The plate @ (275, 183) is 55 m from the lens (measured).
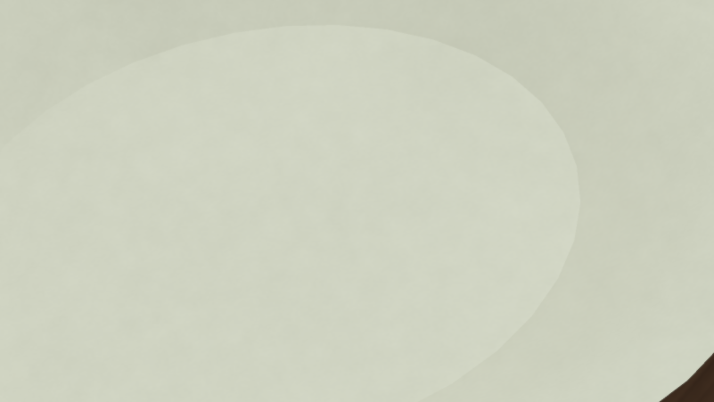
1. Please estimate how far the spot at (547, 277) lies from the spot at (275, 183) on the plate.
5.3cm.
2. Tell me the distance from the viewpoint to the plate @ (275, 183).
I think there's been a mix-up: it looks like 55cm, not 55 m.
